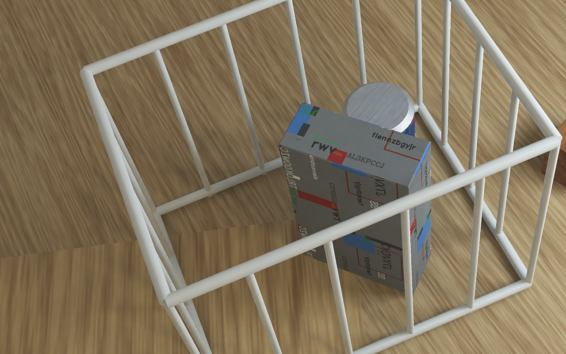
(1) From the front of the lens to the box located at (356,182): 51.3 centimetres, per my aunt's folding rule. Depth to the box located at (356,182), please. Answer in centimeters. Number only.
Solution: 51.3
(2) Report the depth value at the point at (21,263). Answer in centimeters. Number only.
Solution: 65.6
